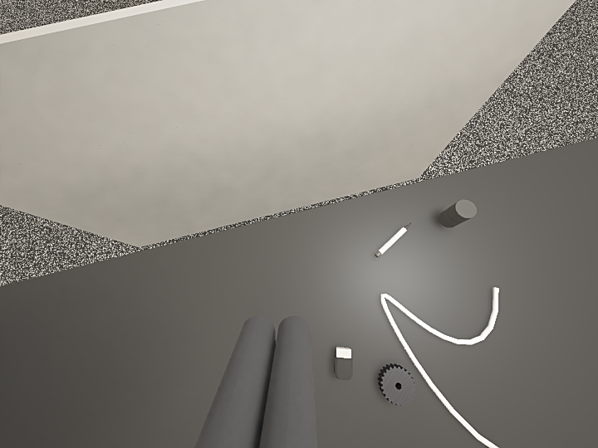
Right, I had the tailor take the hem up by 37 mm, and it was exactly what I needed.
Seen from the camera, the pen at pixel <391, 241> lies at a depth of 376 mm.
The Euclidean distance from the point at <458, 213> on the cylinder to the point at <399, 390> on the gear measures 265 mm.
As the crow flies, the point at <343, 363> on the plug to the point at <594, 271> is 419 mm.
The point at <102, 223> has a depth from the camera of 785 mm.
